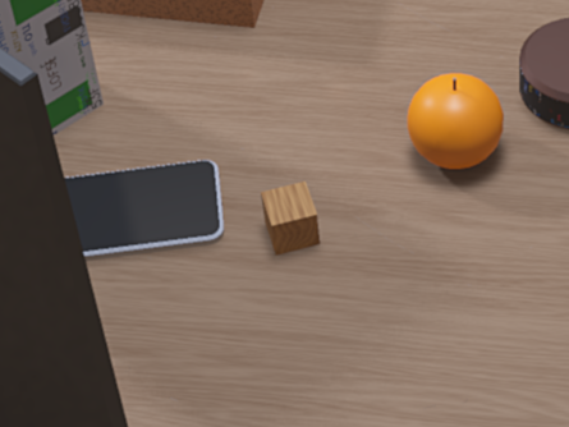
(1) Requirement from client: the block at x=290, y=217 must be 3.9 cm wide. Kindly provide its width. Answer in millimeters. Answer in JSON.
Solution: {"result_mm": 32}
